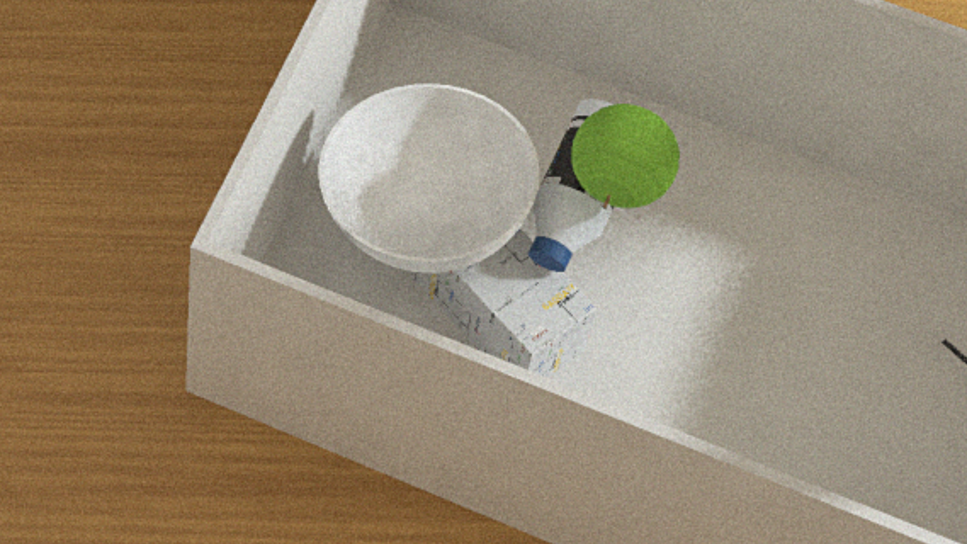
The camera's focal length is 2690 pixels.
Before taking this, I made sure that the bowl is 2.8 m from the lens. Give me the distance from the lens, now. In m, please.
Based on your figure, 2.8 m.
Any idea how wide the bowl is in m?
0.21 m
